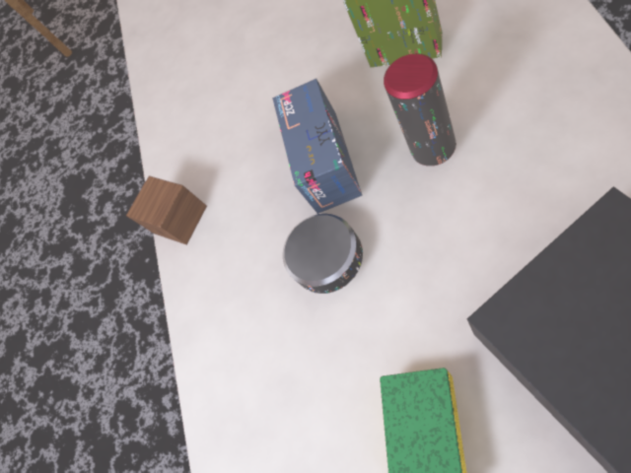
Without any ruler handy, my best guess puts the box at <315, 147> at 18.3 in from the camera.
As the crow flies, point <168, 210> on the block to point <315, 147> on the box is 7.7 in.
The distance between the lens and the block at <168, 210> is 26.3 in.
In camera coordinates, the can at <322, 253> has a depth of 23.5 in.
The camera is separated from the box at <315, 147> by 24 in.
